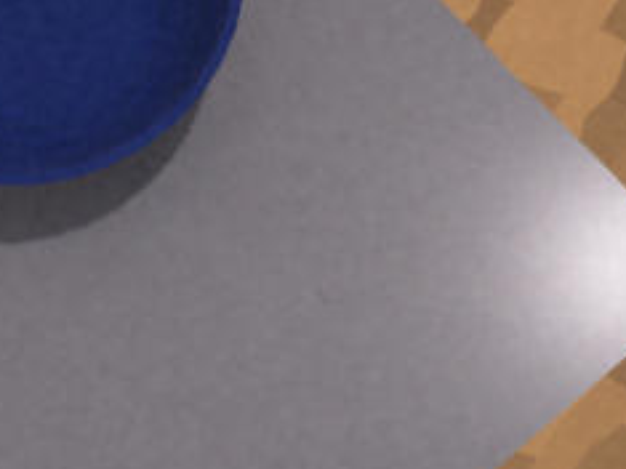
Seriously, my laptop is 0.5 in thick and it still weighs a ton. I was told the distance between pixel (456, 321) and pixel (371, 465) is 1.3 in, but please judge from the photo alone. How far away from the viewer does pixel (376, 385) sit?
10.9 in

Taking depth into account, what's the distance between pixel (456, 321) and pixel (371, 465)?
1.7 in

